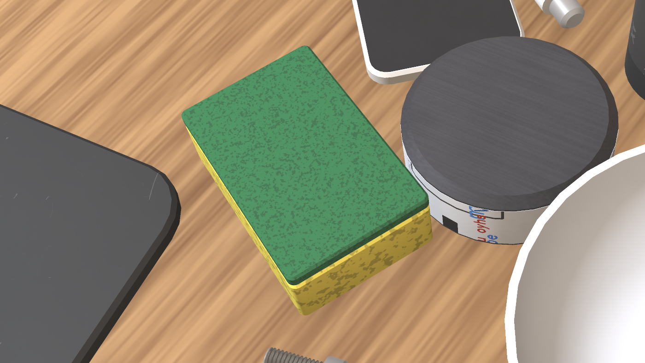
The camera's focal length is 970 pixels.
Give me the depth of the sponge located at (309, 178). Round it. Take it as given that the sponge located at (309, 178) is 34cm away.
From what you told me, 34cm.
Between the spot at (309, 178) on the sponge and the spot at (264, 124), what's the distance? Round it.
3cm
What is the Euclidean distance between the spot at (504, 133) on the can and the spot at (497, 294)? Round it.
I get 6cm.
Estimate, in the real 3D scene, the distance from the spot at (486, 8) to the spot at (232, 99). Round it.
It comes to 12cm.
